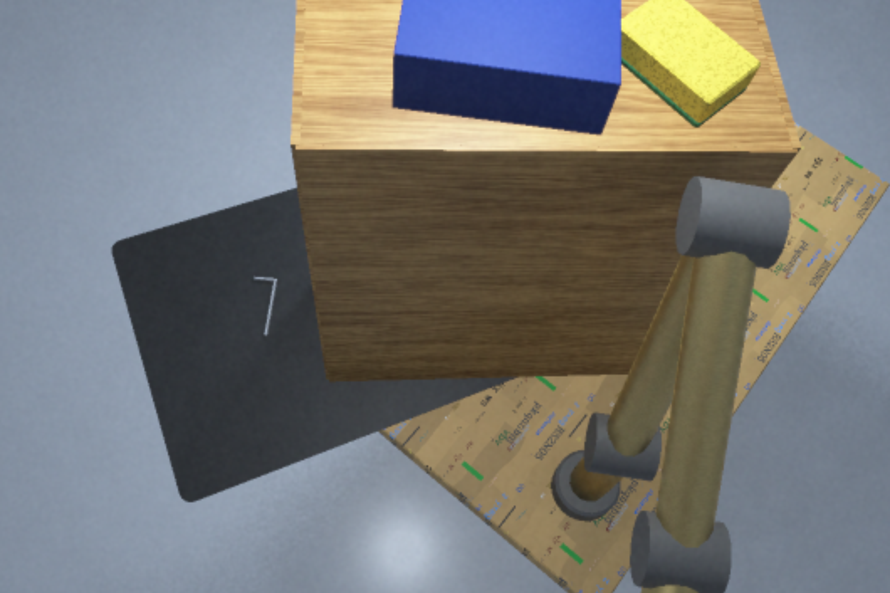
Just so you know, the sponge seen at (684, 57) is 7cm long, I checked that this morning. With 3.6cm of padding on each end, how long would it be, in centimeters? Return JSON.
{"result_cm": 14.2}
